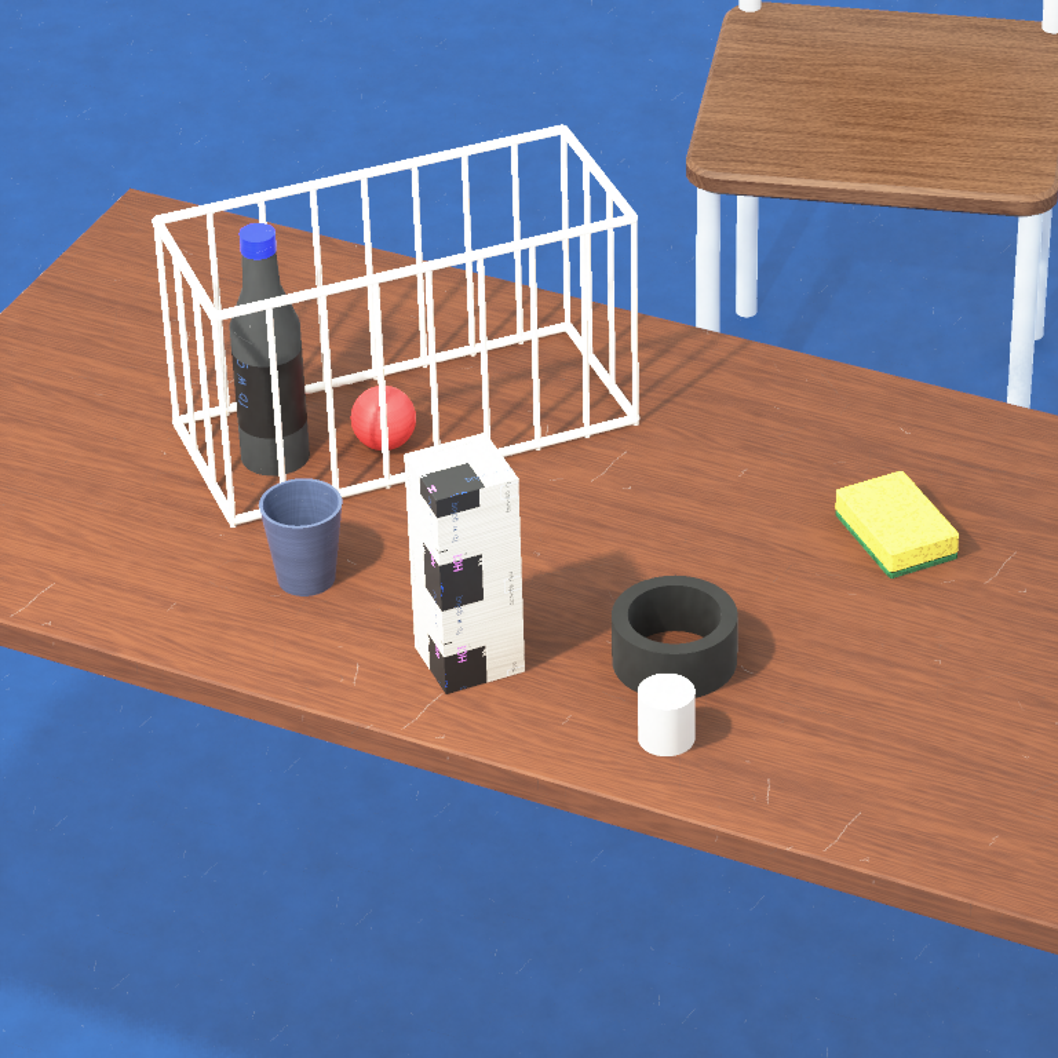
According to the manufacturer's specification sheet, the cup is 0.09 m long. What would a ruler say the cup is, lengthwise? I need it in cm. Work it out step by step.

True span = 9.0 cm (given)
Answer: 9.0 cm
